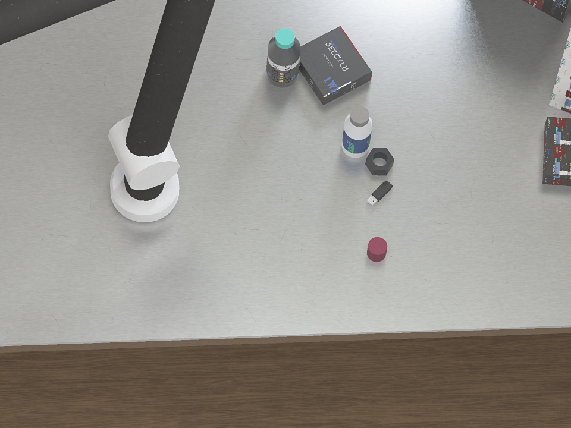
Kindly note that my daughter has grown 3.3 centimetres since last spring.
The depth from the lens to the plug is 410 centimetres.
